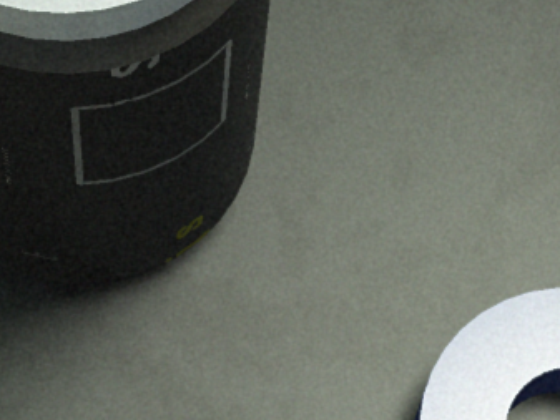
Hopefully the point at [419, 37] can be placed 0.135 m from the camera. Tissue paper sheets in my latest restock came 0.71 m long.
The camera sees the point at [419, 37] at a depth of 0.54 m.
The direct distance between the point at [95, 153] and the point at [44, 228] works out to 0.043 m.
